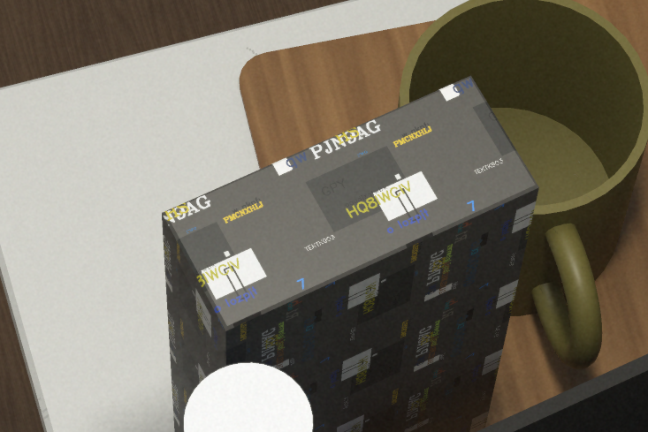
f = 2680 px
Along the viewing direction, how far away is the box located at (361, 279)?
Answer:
0.7 m.
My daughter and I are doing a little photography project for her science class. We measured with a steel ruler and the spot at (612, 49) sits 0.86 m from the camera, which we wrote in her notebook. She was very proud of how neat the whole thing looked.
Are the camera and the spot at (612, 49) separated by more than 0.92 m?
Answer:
No.
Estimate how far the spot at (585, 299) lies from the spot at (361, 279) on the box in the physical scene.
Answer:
0.14 m.
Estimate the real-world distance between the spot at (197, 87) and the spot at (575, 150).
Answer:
0.13 m.
